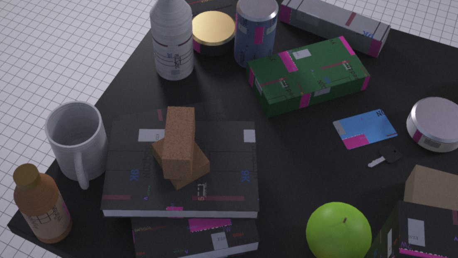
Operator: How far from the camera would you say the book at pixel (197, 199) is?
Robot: In camera coordinates, the book at pixel (197, 199) has a depth of 28.2 inches.
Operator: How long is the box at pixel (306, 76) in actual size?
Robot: The span of the box at pixel (306, 76) along its longest direction is 7.2 inches.
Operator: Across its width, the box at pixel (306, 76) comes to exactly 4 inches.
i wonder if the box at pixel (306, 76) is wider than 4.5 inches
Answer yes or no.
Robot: no
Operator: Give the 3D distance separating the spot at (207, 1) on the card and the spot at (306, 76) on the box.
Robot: A straight line from the spot at (207, 1) on the card to the spot at (306, 76) on the box would be 10.9 inches long.
